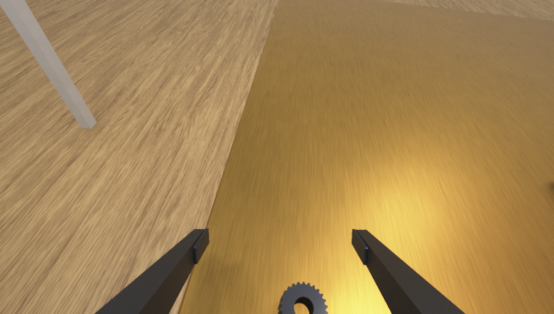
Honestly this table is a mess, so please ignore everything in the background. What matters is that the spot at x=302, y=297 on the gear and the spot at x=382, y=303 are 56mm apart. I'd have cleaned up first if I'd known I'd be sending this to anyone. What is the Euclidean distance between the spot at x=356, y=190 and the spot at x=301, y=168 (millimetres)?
53 millimetres
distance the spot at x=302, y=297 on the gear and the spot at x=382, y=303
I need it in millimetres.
56 millimetres
